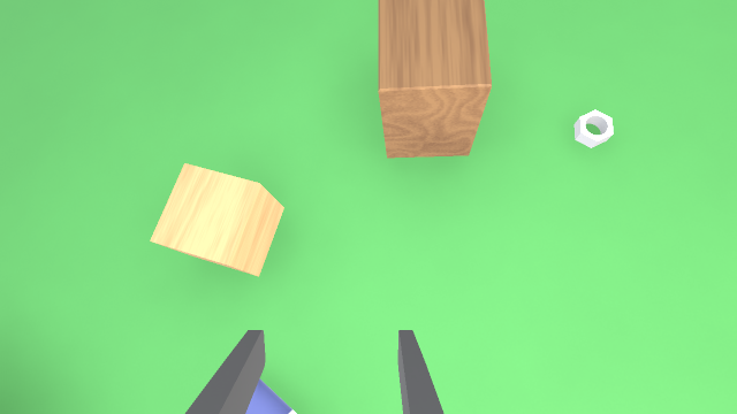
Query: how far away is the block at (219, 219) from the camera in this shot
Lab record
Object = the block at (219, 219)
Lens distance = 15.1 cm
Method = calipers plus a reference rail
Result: 15.1 cm
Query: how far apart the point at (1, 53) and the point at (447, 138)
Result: 24.3 cm
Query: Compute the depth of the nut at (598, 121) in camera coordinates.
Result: 17.8 cm
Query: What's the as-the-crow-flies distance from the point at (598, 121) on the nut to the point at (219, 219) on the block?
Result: 16 cm
